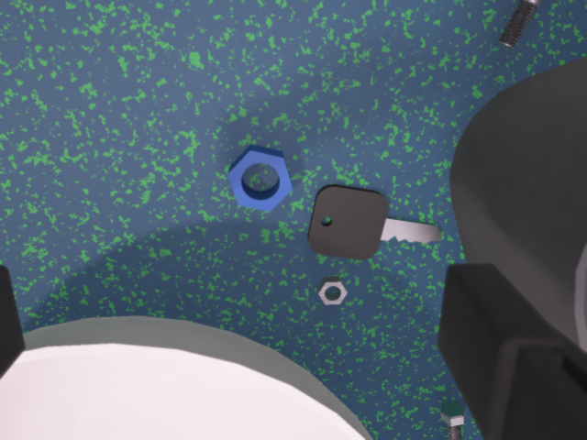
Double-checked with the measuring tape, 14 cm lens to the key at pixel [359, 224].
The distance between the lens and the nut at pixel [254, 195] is 13.2 cm.
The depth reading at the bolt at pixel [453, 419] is 16.3 cm.
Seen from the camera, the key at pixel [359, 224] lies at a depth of 14 cm.
